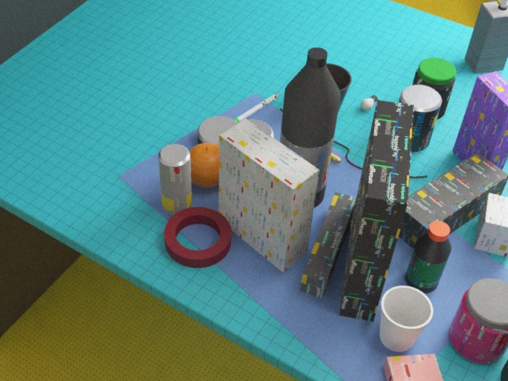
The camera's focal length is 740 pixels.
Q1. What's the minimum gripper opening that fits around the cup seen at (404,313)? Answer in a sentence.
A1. I'd estimate 74mm.

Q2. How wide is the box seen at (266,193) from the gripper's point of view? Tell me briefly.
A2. Around 187mm, I'd say.

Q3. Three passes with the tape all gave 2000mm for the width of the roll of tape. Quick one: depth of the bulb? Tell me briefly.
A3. Somewhere near 1470mm.

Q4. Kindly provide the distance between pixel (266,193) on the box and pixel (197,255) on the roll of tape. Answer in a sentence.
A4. They're about 170mm apart.

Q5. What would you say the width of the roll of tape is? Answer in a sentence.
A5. Roughly 110mm. The 2000mm figure must have the wrong number or unit.

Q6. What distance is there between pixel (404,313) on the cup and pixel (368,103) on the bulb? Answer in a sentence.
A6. They're about 492mm apart.

